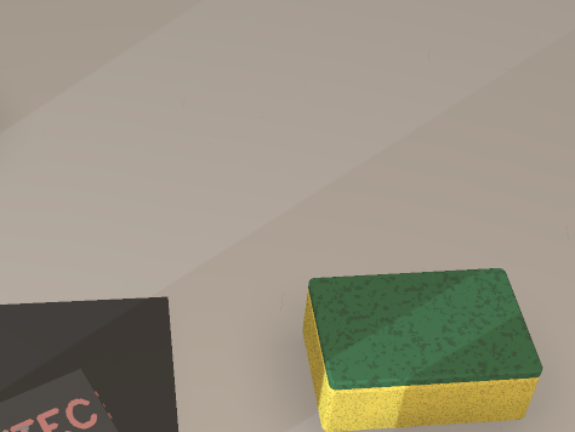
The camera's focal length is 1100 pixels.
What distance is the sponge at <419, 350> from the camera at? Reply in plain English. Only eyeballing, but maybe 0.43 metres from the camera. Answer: Around 0.528 metres.
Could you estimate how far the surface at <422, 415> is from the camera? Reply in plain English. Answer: Somewhere near 0.538 metres.
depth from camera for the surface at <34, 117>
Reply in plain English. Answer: Its depth is about 0.687 metres.
